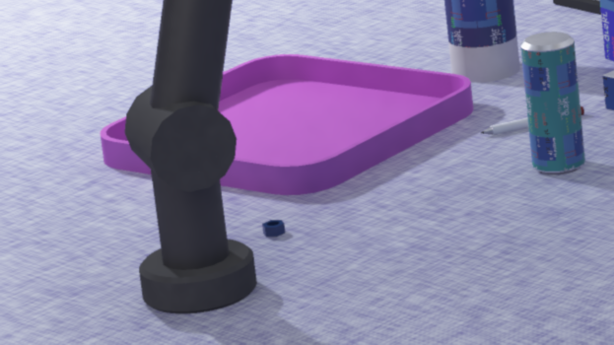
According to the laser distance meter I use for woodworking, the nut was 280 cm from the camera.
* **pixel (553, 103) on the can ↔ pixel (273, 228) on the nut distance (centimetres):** 30
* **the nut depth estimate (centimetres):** 280
